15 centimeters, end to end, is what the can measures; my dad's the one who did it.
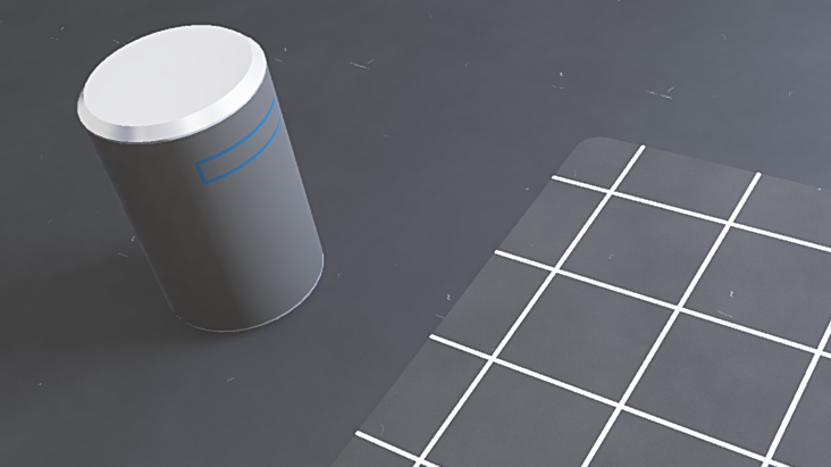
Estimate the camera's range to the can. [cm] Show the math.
Real span ≈ 15.0 cm (from the question)
Edge pixels: (154, 33), (252, 327)
Span in the image = √((252 − 154)² + (327 − 33)²) = 310 px
Focal length ≈ 990 px
Distance = focal length × real span / span in the image = 990 × 15.0 / 310 = 47.9 cm
